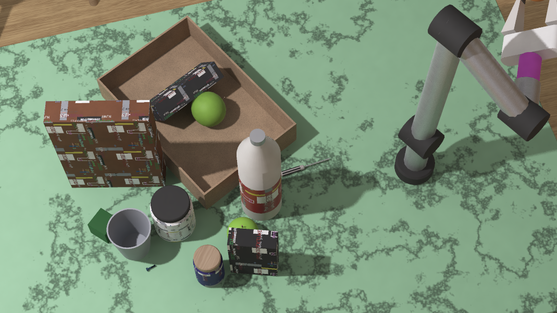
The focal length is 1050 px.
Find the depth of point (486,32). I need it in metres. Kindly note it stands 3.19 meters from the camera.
3.19 meters.
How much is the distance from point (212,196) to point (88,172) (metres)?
0.35 meters
